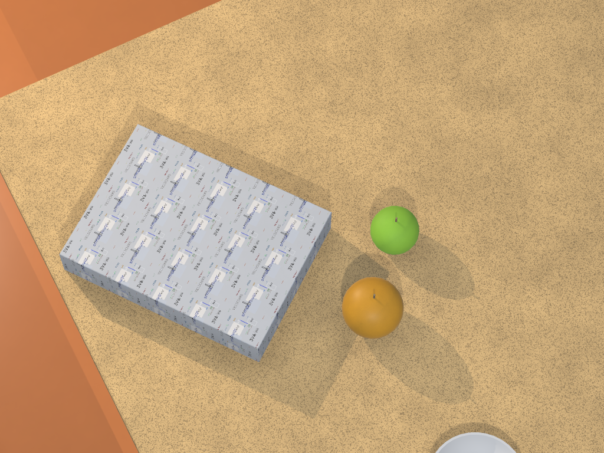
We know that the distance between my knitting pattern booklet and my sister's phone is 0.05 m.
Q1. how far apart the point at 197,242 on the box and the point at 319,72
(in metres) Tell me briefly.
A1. I'd say 0.33 m.

